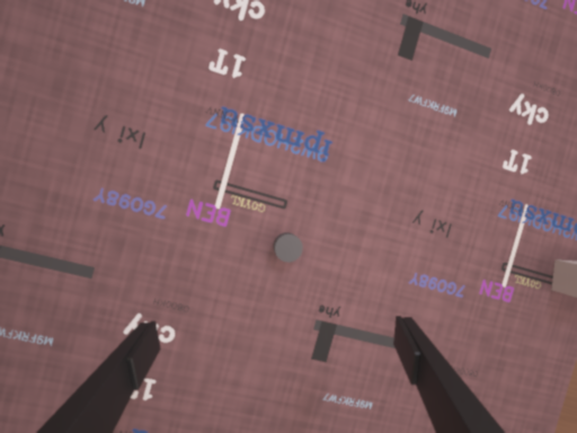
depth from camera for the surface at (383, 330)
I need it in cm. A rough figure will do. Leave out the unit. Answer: 24
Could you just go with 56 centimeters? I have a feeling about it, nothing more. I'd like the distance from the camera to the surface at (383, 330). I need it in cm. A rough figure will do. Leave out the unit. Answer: 24
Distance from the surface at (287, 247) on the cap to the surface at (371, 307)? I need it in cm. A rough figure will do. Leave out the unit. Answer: 8
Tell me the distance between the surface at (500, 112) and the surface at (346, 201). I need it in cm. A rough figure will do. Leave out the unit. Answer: 13
